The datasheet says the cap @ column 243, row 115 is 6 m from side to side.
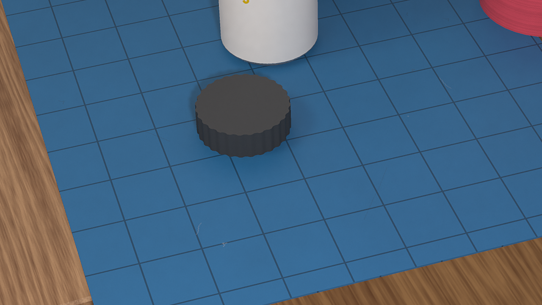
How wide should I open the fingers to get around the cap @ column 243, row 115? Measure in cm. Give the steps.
6 m can't be right, so I'll go by the picture.
Distance from the camera ≈ 98.5 cm
Edges: (195, 118), (290, 113)
Span in the image = √((290 - 195)² + (118 - 113)²) = 95 px
Focal length ≈ 1570 px
True span = distance from the camera · span in the image / focal length = 98.5 · 95 / 1570 = 6.0 cm
